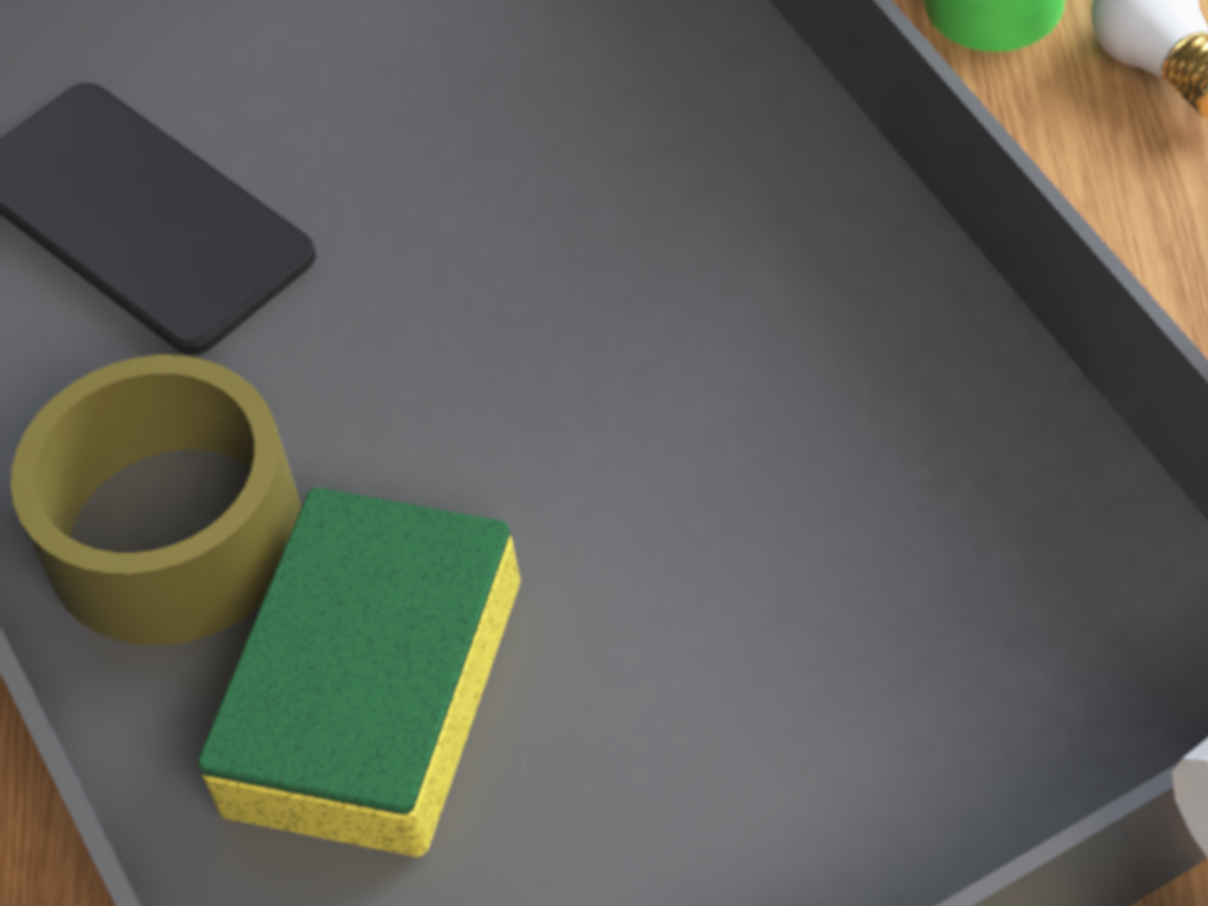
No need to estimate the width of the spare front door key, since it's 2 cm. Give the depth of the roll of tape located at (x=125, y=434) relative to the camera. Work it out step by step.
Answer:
Real size ≈ 8.9 cm
Opposite edges: (34, 550), (283, 450)
Size in pixels = sqrt((283 - 34)^2 + (550 - 450)^2) = 268 px
Focal length ≈ 2640 px
Depth = focal length * real size / size in pixels = 2640 * 8.9 / 268 = 87.7 cm
